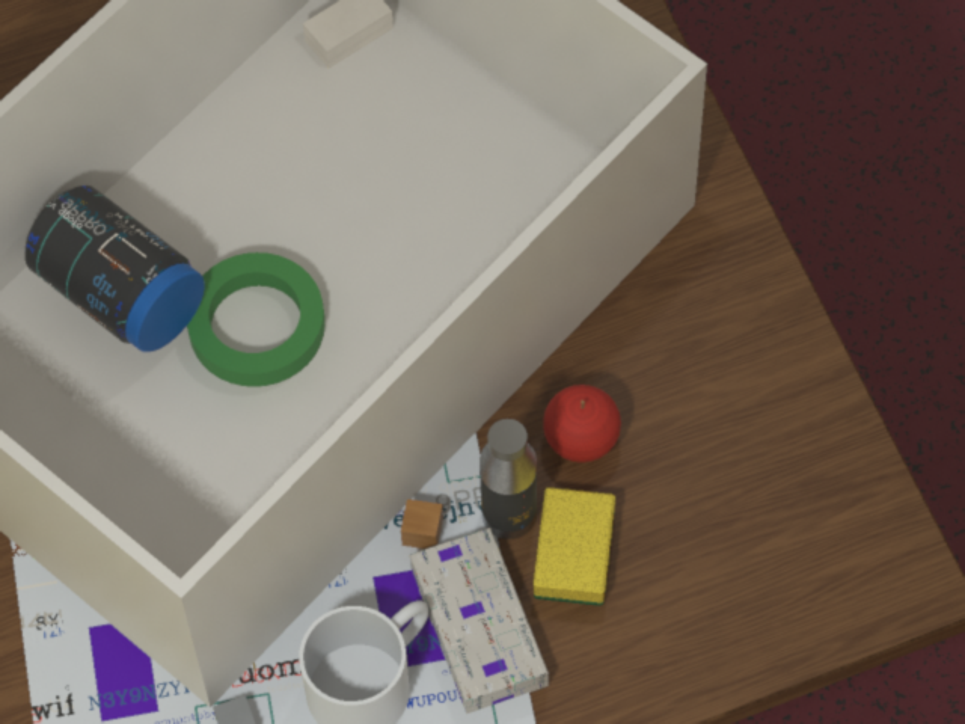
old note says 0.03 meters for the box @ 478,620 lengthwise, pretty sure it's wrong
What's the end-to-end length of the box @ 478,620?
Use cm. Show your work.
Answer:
Distance from the camera ≈ 240.7 cm
Opposite edges: (449, 542), (509, 699)
Span in pixels = sqrt((509 - 449)^2 + (699 - 542)^2) = 168 px
Focal length ≈ 3060 px
Physical span = distance from the camera * span in pixels / focal length = 240.7 * 168 / 3060 = 13.2 cm
